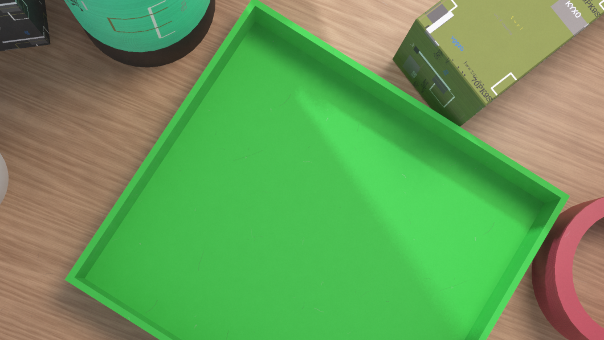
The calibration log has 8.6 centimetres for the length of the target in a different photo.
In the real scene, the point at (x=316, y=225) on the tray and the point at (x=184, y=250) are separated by 8.4 centimetres, point to point.
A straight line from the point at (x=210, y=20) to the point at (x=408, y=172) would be 15.9 centimetres long.
